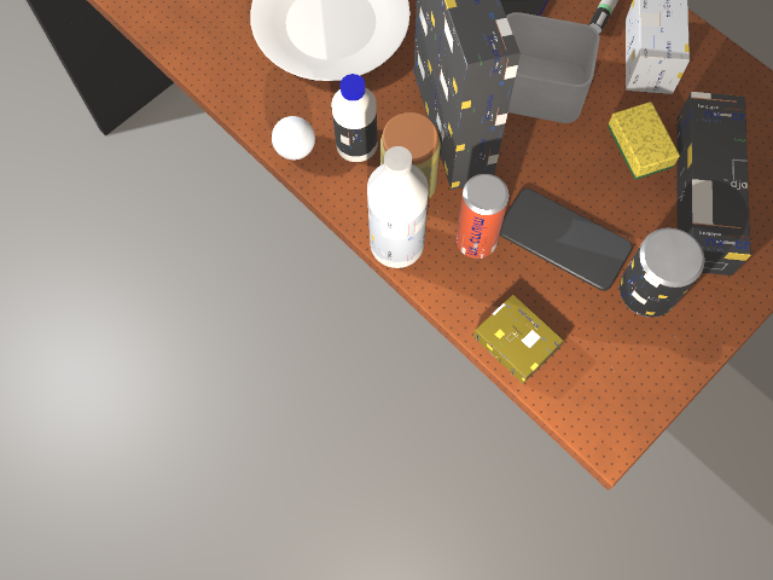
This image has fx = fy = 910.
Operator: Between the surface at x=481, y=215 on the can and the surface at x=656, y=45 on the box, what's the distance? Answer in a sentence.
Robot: A string stretched from the surface at x=481, y=215 on the can to the surface at x=656, y=45 on the box would measure 36.5 cm.
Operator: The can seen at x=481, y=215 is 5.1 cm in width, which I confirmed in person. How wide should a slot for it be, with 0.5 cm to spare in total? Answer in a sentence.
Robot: It works out to 5.6 cm.
